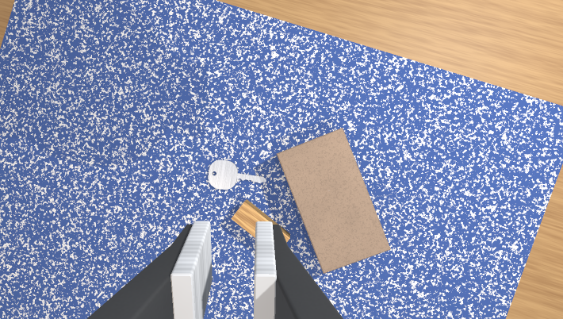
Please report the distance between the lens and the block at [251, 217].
288 millimetres
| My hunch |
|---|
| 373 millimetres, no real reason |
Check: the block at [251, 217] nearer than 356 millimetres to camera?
yes
